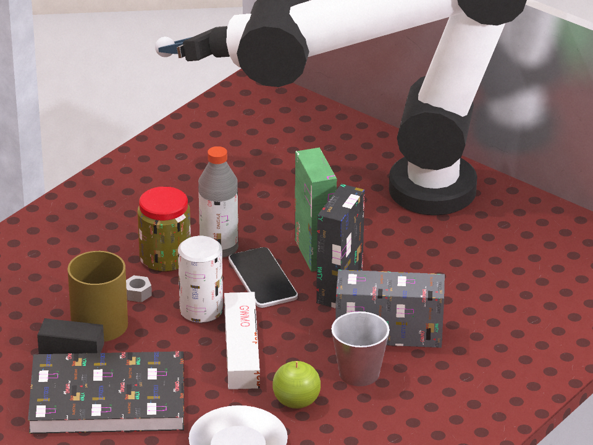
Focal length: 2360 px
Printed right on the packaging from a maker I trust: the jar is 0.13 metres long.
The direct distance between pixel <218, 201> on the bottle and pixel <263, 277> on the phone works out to 0.13 metres.
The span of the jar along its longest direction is 0.13 metres.
